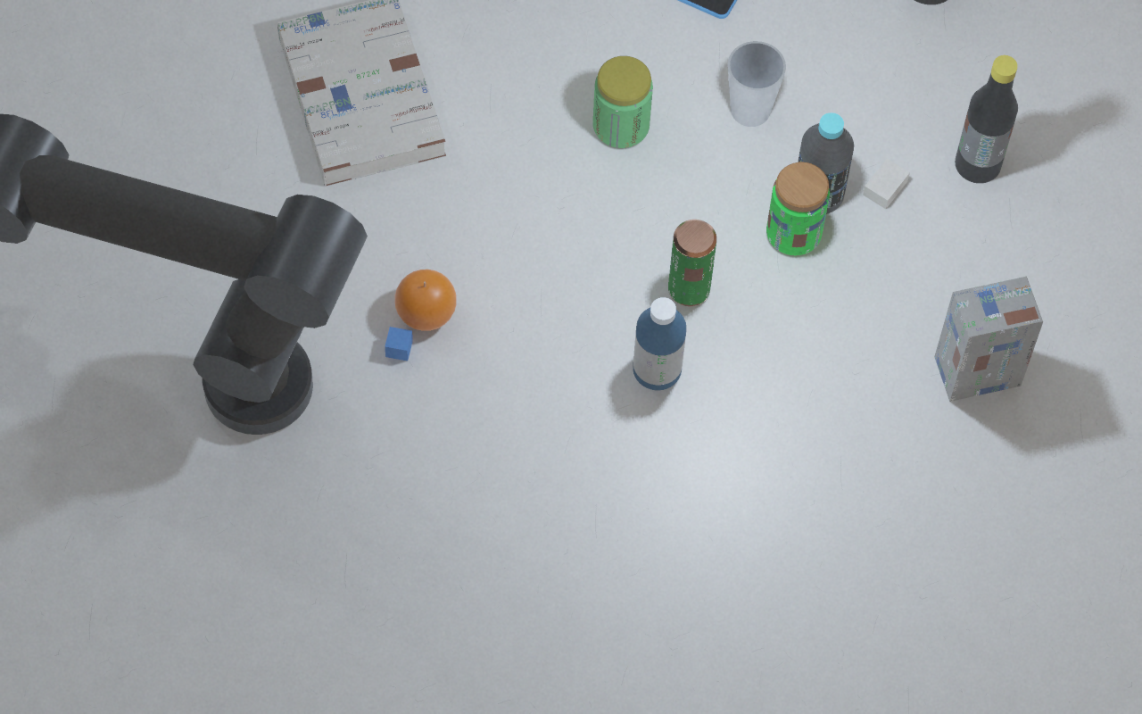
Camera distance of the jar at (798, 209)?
363cm
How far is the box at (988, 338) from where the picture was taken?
351cm
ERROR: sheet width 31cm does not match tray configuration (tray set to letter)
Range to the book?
379cm
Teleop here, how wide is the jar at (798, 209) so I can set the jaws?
7cm
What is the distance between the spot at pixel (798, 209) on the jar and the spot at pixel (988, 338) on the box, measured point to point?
29cm
